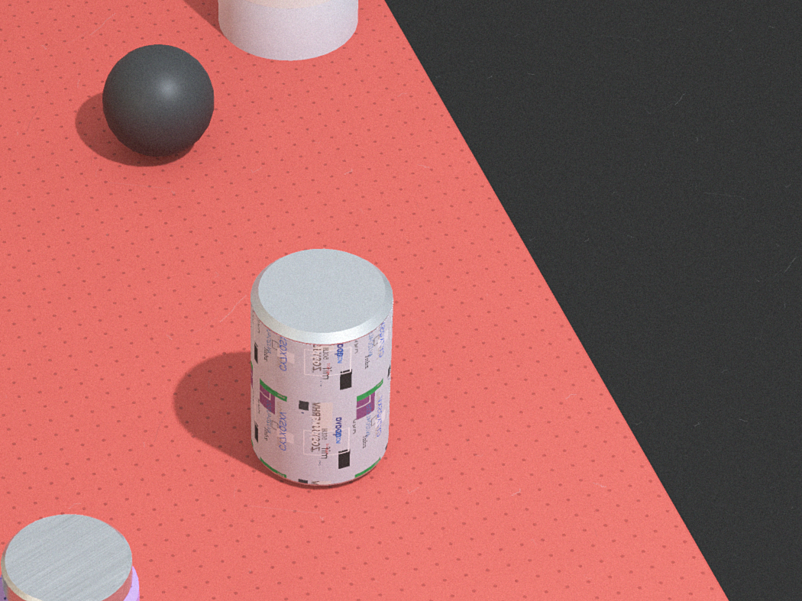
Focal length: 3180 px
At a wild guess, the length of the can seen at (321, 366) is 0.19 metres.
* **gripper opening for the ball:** 0.07 metres
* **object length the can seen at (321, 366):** 0.13 metres
